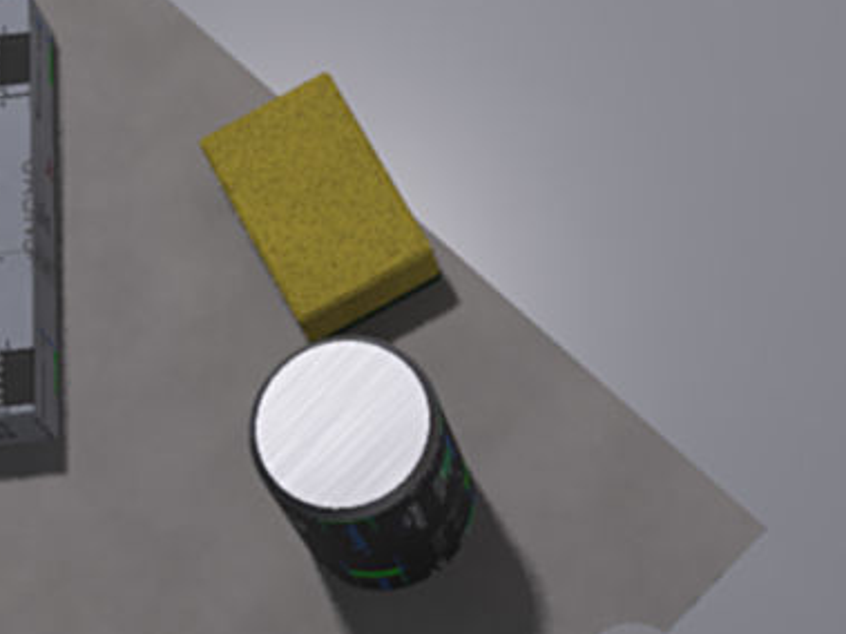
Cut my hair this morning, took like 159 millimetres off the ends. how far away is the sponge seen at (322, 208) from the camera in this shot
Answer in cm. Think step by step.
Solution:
True size: about 6.4 cm
Edges: (254, 246), (387, 172)
Size in pixels = sqrt((387 - 254)^2 + (246 - 172)^2) = 152 px
Focal length: about 2740 px
Distance from the camera = focal length * true size / size in pixels = 2740 * 6.4 / 152 = 115.4 cm
